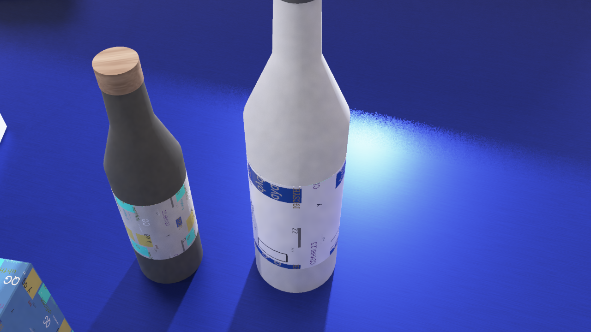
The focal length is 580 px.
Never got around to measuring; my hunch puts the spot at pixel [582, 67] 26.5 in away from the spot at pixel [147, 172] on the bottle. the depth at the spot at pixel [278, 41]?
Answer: Roughly 13.9 in
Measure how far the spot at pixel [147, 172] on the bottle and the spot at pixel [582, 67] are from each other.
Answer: Roughly 23.2 in
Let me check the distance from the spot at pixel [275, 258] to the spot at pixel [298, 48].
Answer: Roughly 8.1 in
